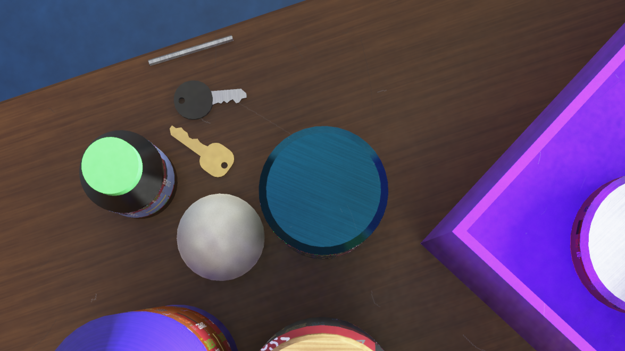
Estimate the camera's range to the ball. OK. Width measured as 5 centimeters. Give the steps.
Real span ≈ 5.0 cm (your figure)
Endpoints: (176, 237), (264, 237)
Span in pixels = 264 − 176 = 88 px
Focal length ≈ 1140 px
Depth = focal length × real span / span in pixels = 1140 × 5.0 / 88 = 64.8 cm
